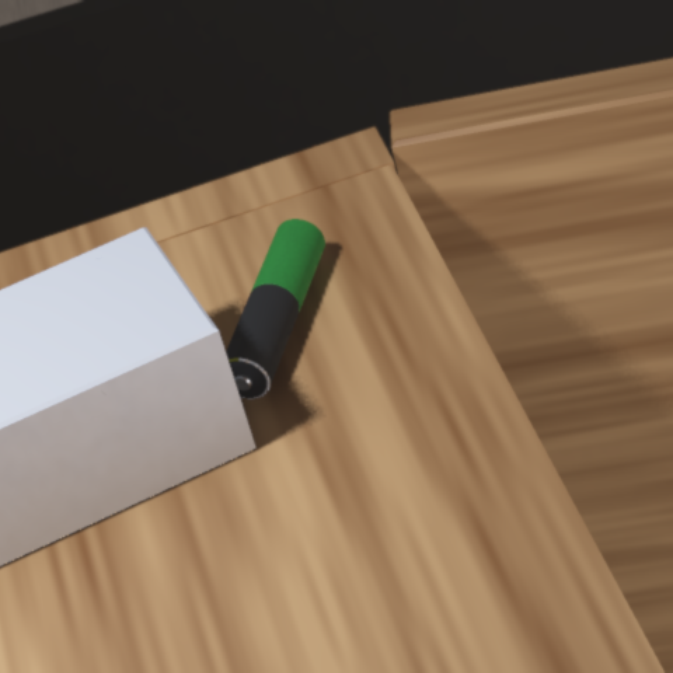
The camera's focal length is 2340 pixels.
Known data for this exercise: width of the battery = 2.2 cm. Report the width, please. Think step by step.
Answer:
Physical size ≈ 2.2 cm (your figure)
There's nothing to calculate: the width is 2.2 cm.
